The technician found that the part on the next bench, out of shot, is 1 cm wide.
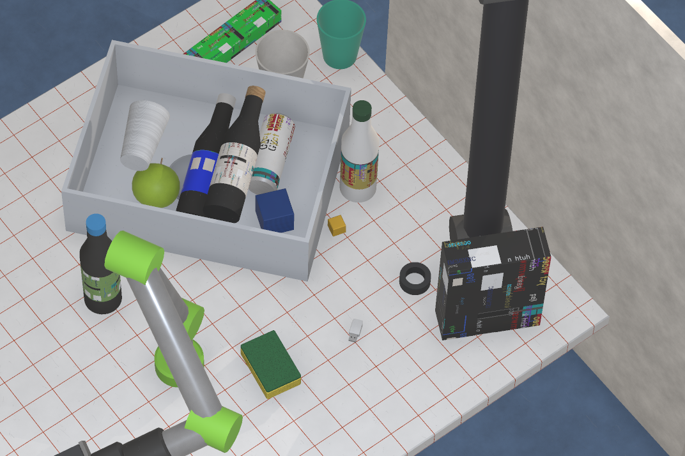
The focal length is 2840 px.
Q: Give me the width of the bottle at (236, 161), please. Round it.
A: My estimate is 6 cm.
